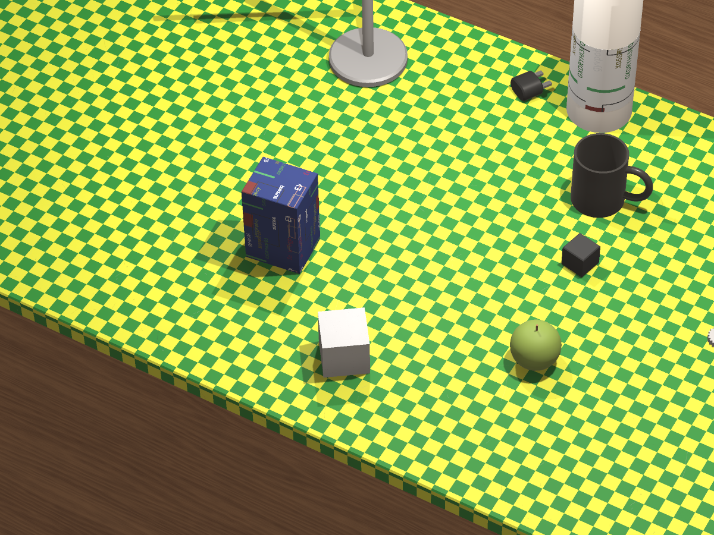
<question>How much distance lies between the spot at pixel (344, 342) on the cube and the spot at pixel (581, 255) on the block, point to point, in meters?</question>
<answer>I get 0.34 metres.</answer>
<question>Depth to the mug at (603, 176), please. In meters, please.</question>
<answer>Roughly 3.17 metres.</answer>
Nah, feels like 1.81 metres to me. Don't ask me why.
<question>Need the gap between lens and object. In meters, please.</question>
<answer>Depth: 3.17 metres.</answer>
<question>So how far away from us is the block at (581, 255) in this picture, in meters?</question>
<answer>Looks like 3.15 metres.</answer>
